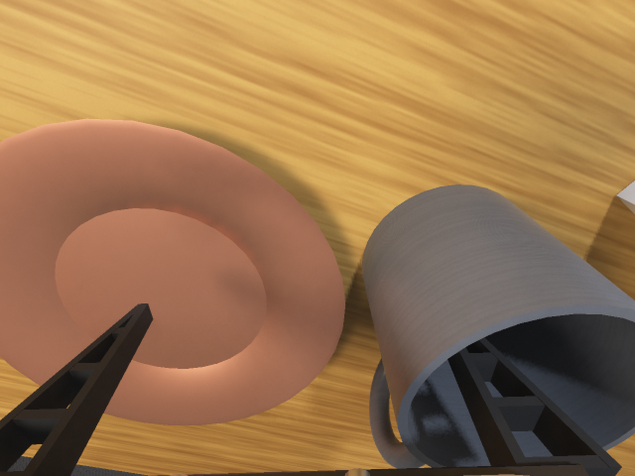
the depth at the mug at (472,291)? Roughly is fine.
Roughly 10 cm.
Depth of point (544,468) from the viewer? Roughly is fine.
7 cm from the camera.
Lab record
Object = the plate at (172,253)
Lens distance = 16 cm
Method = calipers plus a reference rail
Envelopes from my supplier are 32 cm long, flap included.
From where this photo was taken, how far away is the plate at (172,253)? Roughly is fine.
The camera is 16 cm from the plate at (172,253).
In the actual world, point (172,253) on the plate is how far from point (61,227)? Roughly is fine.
Straight line: 5 cm.
